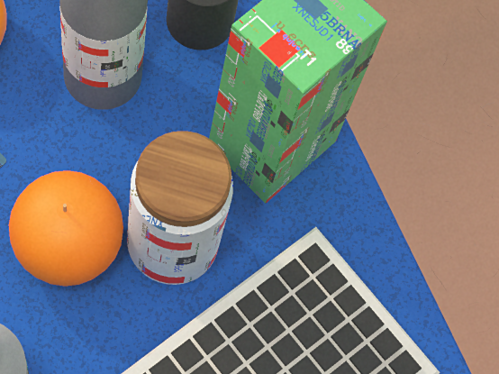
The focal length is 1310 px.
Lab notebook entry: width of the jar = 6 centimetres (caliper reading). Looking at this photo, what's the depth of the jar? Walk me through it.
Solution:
Physical size = 6.0 cm (given)
Endpoints: (130, 198), (226, 217)
Size in the image = sqrt((226 - 130)**2 + (217 - 198)**2) = 98 px
Distance from the camera = focal length * physical size / size in the image = 1310 * 6.0 / 98 = 80.2 cm
